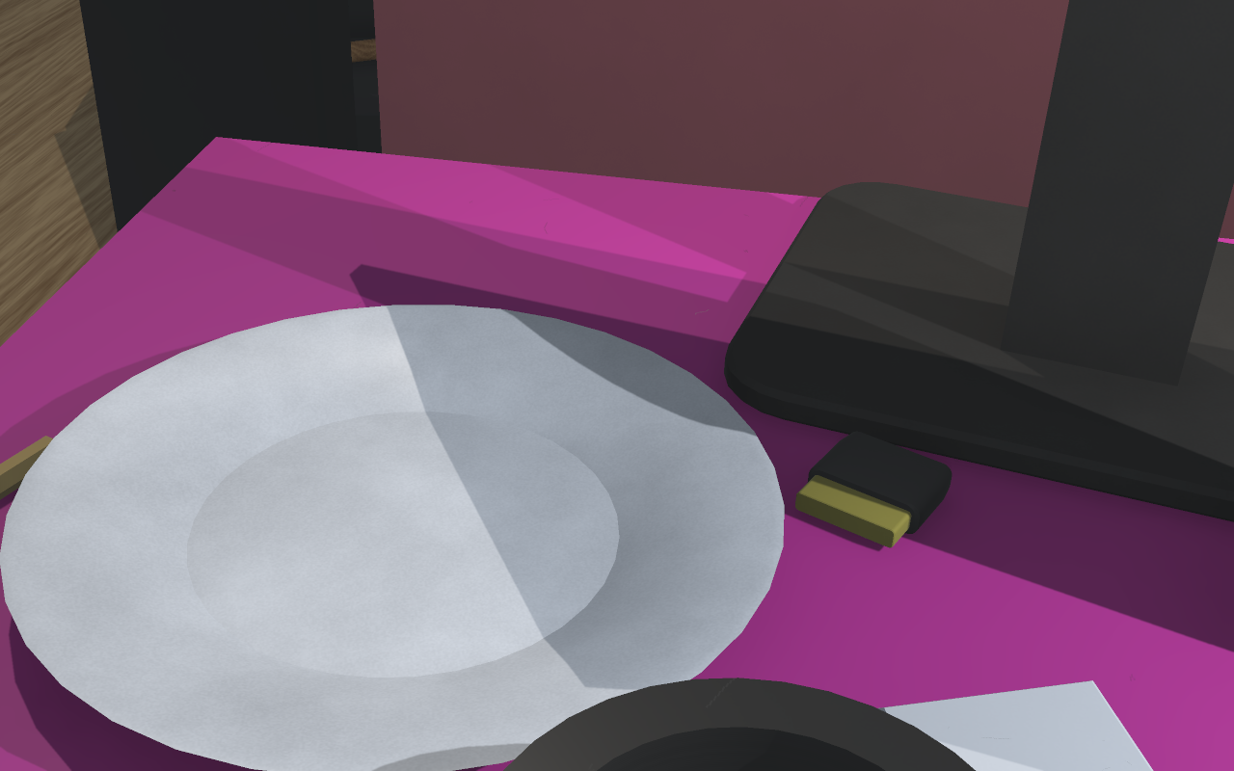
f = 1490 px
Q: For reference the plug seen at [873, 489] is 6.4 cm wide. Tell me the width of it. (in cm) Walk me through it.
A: Real size = 6.4 cm (your figure)
So the width is 6.4 cm.
